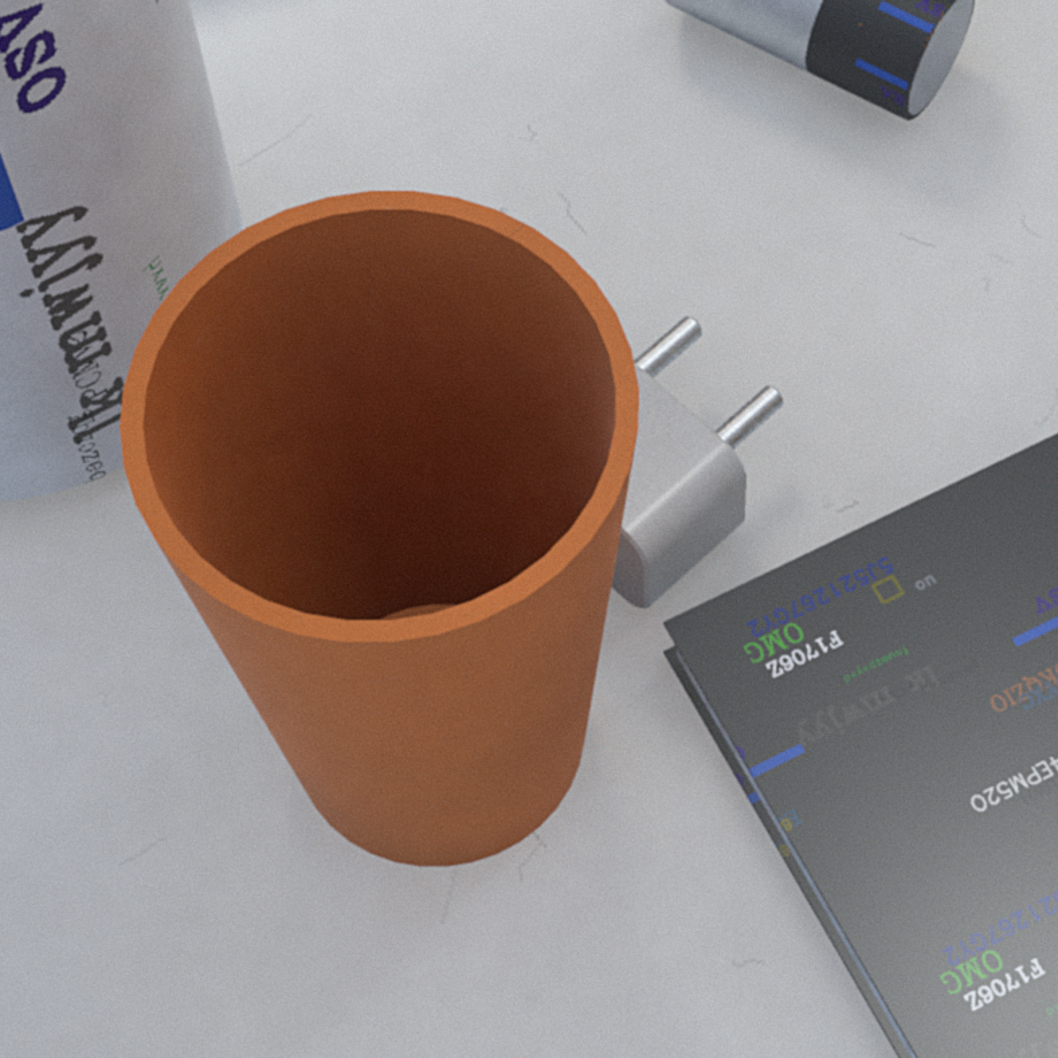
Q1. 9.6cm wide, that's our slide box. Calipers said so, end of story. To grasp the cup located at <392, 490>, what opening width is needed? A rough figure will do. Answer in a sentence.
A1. It's about 6cm across.

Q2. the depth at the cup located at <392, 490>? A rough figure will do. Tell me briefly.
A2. Somewhere near 45cm.

